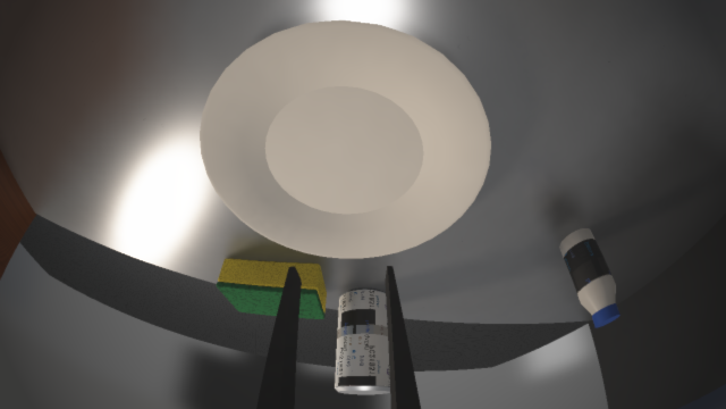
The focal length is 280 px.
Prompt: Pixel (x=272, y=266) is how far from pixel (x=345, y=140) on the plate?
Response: roughly 17.2 centimetres

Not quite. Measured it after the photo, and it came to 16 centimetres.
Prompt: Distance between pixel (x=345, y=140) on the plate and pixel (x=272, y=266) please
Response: 16 centimetres

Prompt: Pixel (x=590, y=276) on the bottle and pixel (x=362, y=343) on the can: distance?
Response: roughly 23.2 centimetres

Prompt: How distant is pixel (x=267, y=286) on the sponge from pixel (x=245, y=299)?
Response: roughly 4 centimetres

